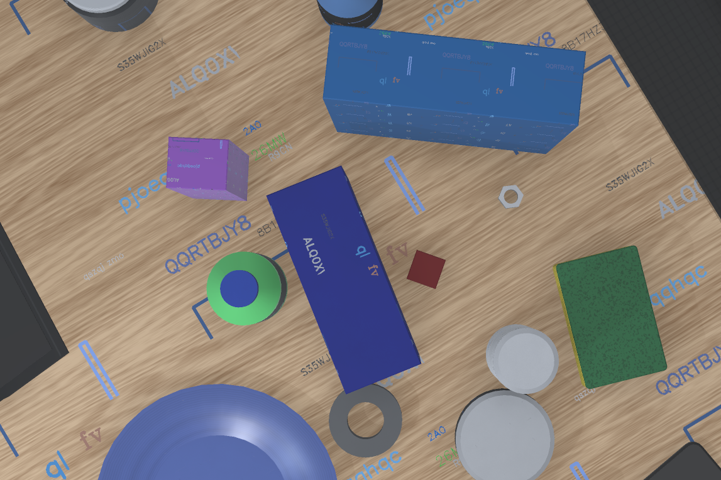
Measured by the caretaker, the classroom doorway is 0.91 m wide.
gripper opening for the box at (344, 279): 0.06 m.
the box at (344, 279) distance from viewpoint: 1.4 m.
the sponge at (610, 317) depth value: 1.56 m.
